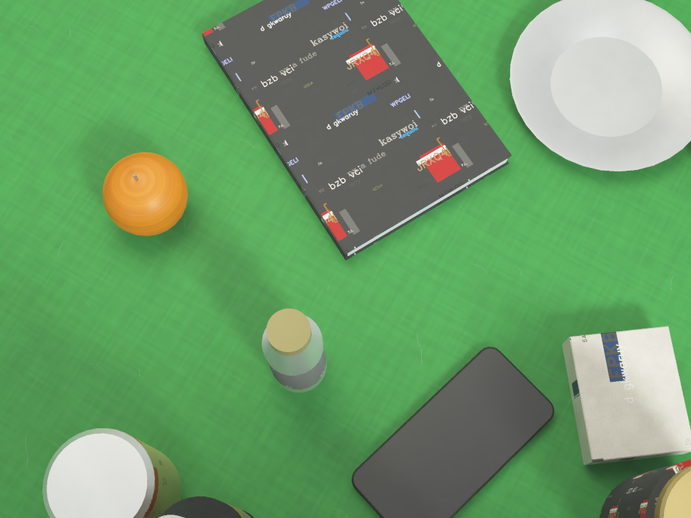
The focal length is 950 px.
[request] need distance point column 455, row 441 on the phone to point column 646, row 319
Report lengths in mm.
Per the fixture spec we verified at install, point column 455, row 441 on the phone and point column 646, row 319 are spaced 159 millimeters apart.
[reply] 159
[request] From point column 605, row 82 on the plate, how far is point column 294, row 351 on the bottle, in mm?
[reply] 331
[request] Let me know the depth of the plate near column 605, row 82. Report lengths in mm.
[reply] 706
